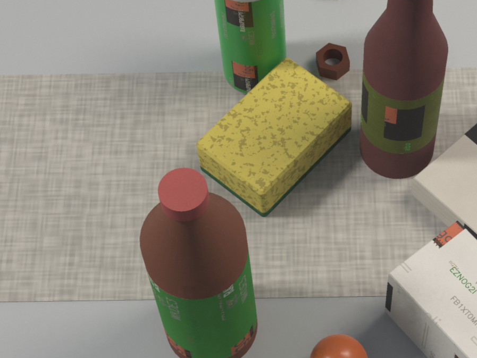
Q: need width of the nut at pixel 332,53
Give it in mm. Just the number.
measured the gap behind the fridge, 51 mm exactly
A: 28
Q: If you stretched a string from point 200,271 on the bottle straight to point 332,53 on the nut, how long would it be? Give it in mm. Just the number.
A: 322
